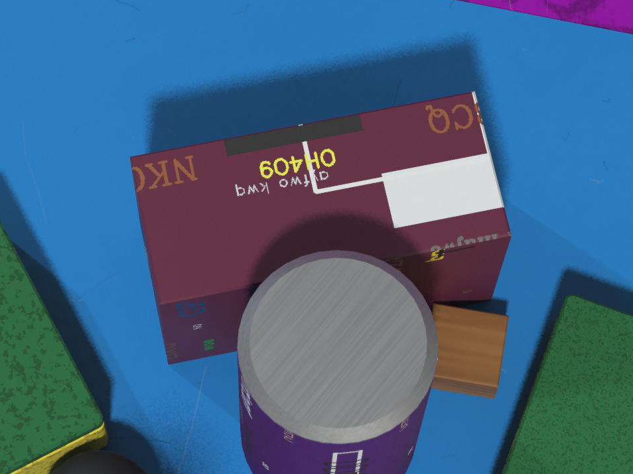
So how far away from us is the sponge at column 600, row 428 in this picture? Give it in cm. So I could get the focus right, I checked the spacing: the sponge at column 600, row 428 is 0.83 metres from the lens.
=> 83 cm
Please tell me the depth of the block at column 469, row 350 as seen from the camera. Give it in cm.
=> 85.2 cm
